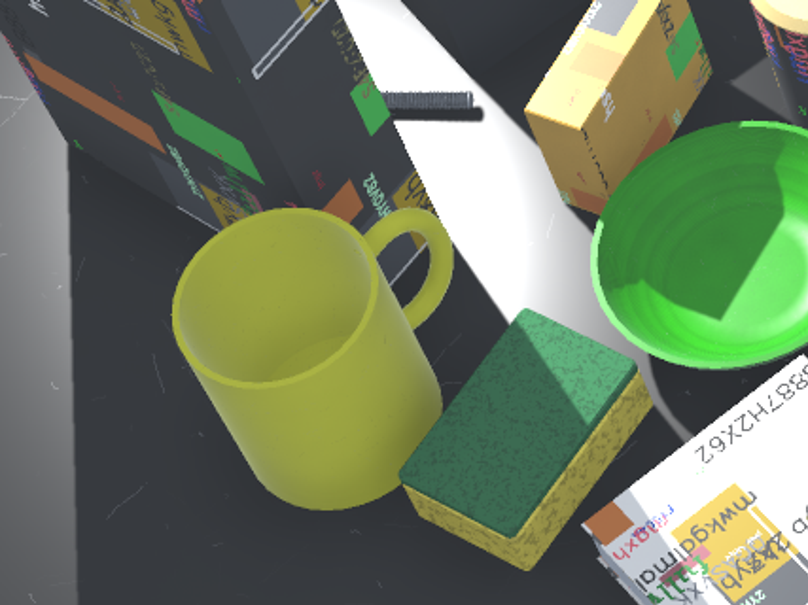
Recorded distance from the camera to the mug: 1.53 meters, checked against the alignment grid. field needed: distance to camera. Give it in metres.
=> 1.53 meters
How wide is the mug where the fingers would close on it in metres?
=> Around 0.08 meters
